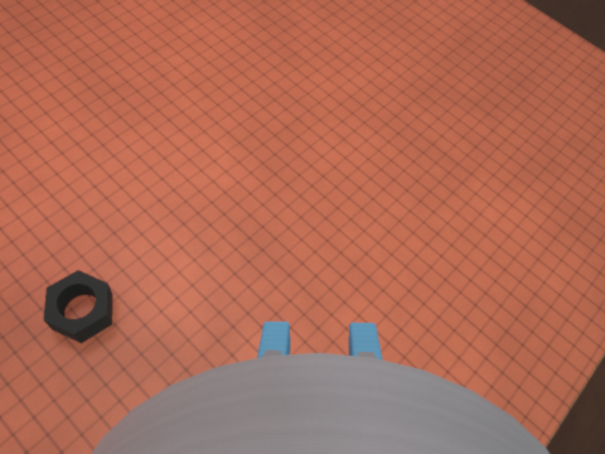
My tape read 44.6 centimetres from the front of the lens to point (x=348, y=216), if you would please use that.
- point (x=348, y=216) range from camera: 44.6 centimetres.
